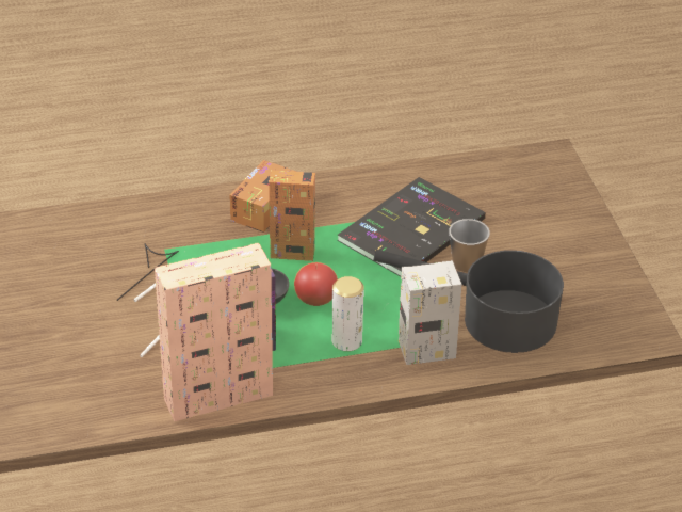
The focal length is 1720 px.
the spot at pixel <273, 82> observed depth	16 ft
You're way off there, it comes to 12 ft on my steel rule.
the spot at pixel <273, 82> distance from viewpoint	12 ft
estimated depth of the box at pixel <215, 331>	7 ft
